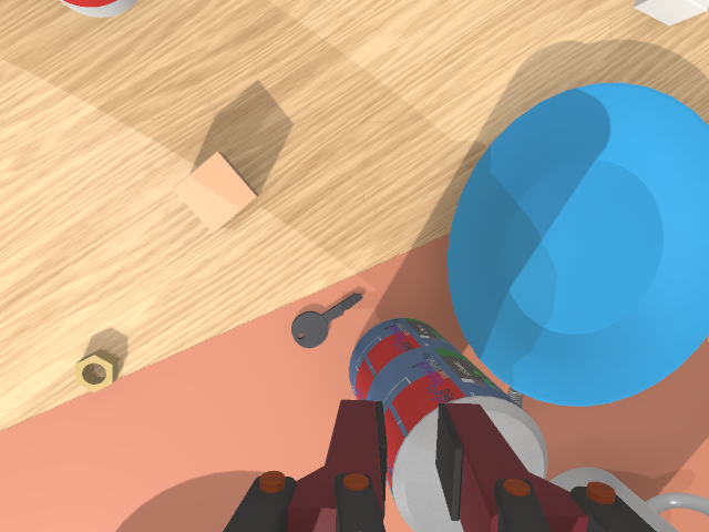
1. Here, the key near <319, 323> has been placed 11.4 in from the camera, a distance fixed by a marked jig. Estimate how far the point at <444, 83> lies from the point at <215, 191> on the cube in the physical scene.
5.8 in
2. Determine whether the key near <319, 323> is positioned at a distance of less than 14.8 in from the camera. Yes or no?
Yes
